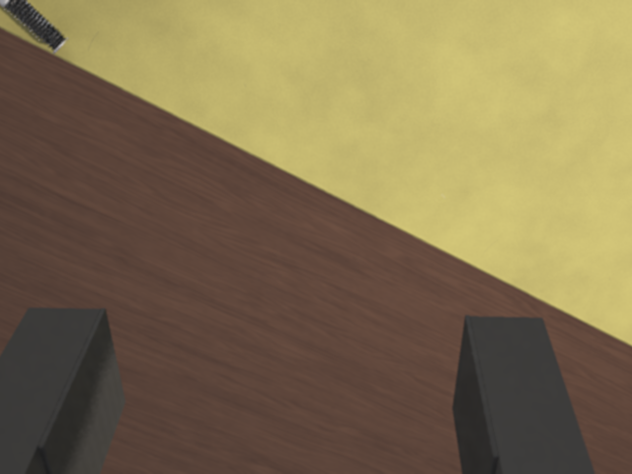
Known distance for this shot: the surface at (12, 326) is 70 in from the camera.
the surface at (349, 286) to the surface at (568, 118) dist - 46 in
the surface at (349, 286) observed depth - 66 in
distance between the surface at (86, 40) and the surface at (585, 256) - 16 in
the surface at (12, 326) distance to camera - 70 in
